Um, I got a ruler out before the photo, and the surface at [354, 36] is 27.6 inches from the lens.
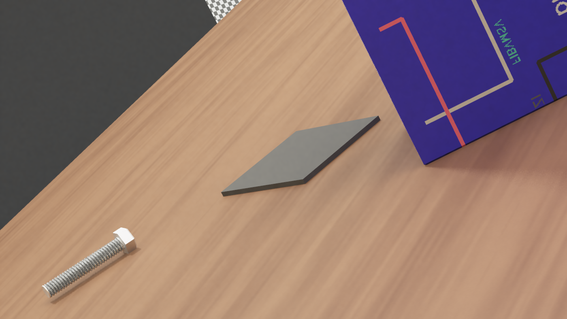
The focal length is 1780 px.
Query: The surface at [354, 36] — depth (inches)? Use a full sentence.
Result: Measured from the camera, the surface at [354, 36] is 27.6 inches away.
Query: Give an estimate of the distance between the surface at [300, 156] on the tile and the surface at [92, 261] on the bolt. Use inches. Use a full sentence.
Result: Taking depth into account, the surface at [300, 156] on the tile and the surface at [92, 261] on the bolt are 3 inches apart.
